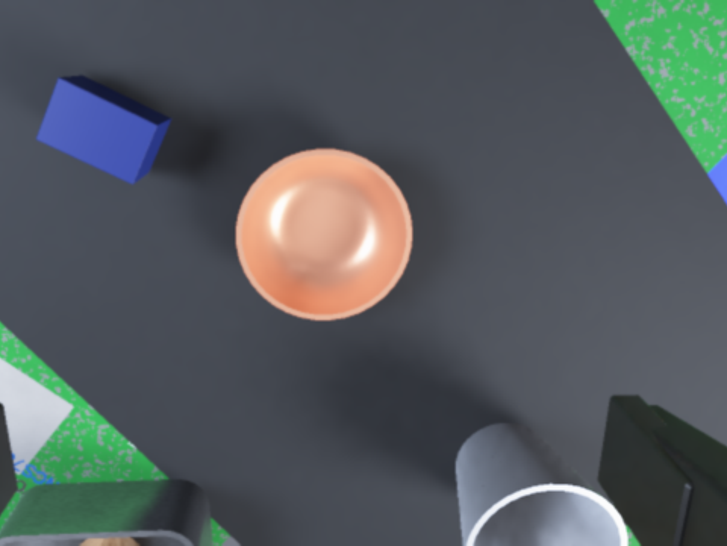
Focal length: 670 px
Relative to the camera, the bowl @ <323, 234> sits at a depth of 39.4 cm.
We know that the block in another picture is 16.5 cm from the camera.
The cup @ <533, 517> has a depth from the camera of 44.6 cm.
